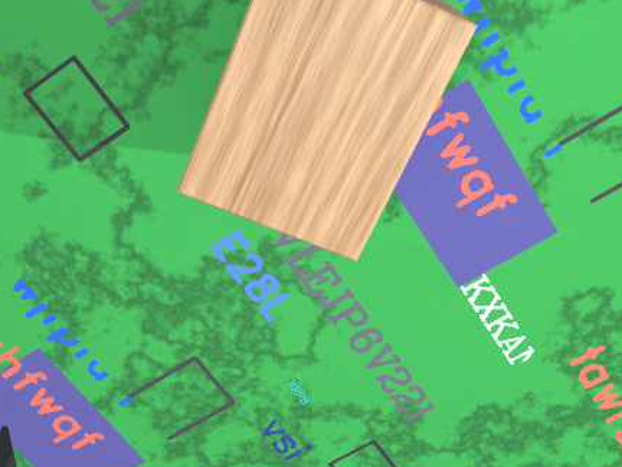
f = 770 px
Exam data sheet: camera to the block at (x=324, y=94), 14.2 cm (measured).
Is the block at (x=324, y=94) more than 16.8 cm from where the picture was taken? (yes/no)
No
